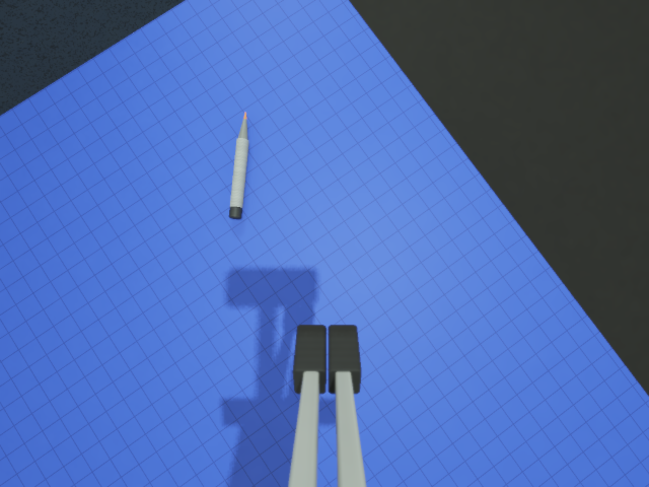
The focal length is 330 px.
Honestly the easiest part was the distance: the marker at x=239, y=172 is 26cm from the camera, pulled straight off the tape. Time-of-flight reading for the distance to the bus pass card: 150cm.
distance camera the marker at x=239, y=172 26cm
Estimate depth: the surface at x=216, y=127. around 27.3cm
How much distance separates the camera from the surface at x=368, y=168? around 27.1cm
